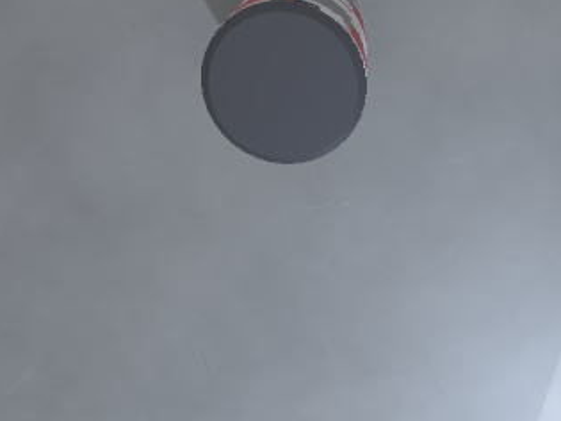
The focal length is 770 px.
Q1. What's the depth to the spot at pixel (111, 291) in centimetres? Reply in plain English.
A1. The depth is 52.6 centimetres.

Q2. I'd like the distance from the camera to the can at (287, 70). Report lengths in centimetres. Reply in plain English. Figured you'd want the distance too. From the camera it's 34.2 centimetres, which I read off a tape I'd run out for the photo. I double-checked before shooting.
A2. It's 34.2 centimetres away.

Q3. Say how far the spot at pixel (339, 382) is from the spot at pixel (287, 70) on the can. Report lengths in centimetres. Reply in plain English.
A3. 27 centimetres

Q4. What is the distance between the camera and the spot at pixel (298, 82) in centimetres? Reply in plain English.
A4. That's 34.4 centimetres.

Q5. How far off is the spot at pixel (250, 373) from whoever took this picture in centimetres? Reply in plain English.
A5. The camera is 54.1 centimetres from the spot at pixel (250, 373).

